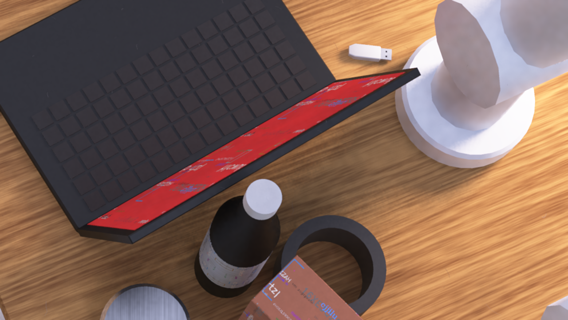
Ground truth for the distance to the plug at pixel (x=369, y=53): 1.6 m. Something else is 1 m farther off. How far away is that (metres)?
2.6 m.
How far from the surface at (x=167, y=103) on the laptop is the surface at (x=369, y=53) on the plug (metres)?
0.2 m.
